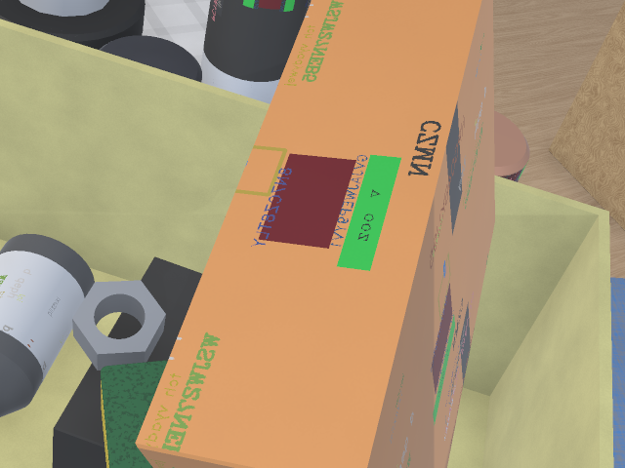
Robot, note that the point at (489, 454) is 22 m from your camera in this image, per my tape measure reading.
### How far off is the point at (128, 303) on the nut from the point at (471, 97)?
around 8.5 inches

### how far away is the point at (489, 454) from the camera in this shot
That 22 m doesn't fit this picture. I'd estimate 21.5 inches.

